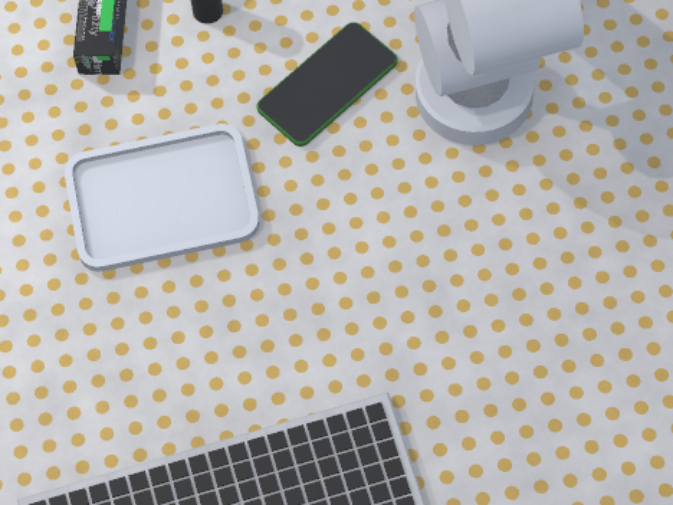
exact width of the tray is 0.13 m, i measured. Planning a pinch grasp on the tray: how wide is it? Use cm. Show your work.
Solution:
Real span = 13.0 cm, as given
No estimate is needed, so the answer is 13.0 cm.
